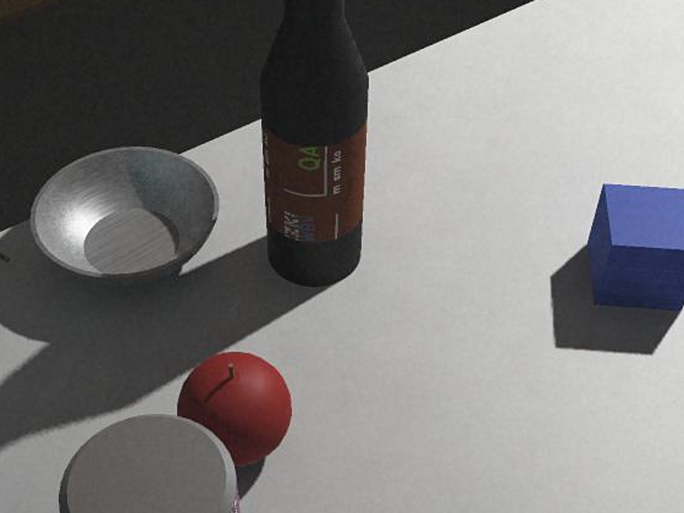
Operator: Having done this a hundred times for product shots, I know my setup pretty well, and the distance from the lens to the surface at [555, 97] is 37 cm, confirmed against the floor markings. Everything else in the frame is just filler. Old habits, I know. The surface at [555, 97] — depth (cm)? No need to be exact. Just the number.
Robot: 37
